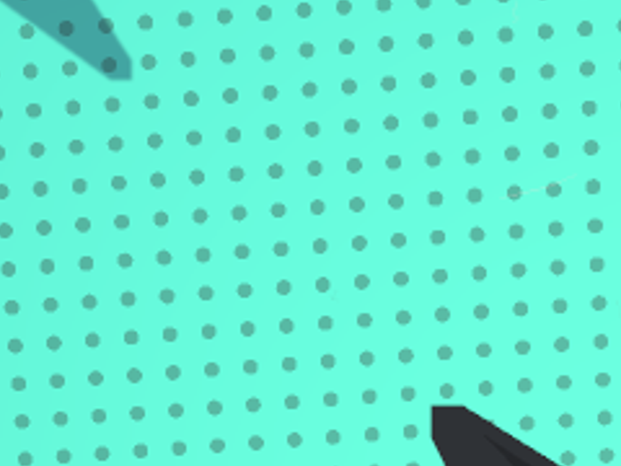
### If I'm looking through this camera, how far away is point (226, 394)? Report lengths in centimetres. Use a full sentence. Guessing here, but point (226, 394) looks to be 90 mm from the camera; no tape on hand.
The range from the camera to point (226, 394) is 20.8 cm.

